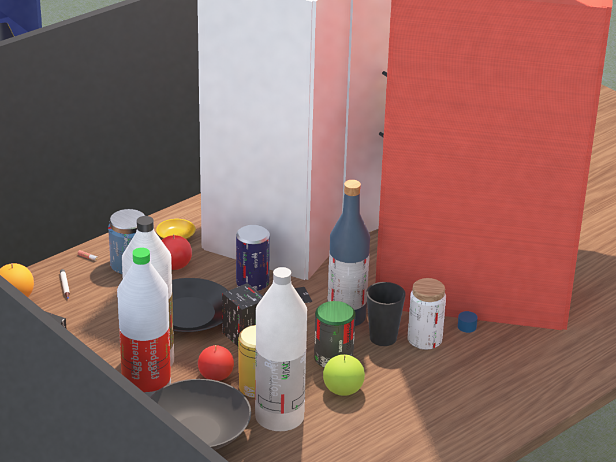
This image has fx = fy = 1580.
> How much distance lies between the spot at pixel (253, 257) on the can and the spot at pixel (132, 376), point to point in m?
About 0.42 meters
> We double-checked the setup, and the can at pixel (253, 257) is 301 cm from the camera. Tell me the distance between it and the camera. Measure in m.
3.01 meters
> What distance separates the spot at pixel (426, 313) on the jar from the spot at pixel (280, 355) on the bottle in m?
About 0.36 meters
